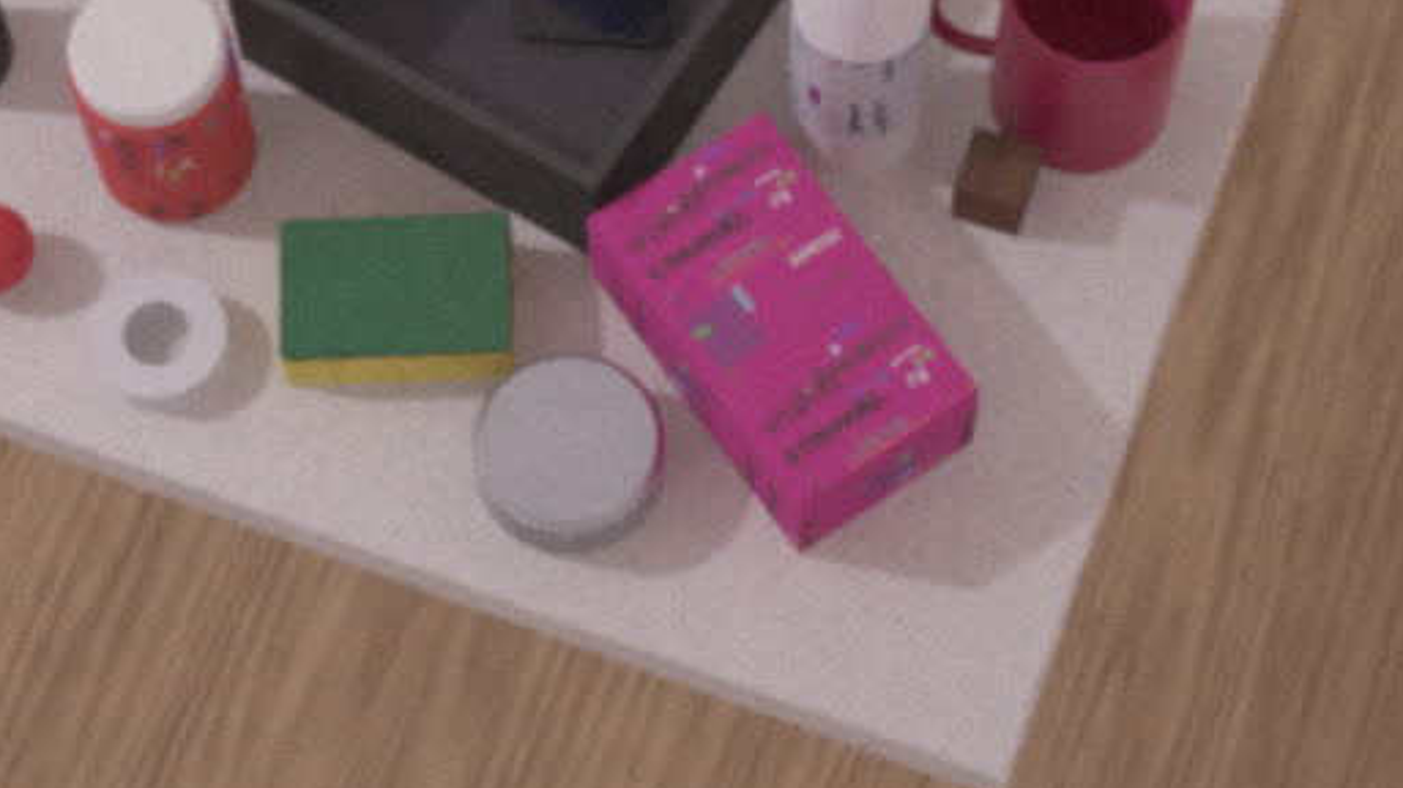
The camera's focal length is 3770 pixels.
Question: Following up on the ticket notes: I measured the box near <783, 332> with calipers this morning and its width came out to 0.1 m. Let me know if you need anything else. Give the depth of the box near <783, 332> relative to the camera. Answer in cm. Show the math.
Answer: Actual span = 10.0 cm (given)
Edge pixels: (687, 398), (876, 259)
Span in pixels = √((876 − 687)² + (398 − 259)²) = 235 px
Distance = focal length × actual span ÷ span in pixels = 3770 × 10.0 ÷ 235 = 160.4 cm
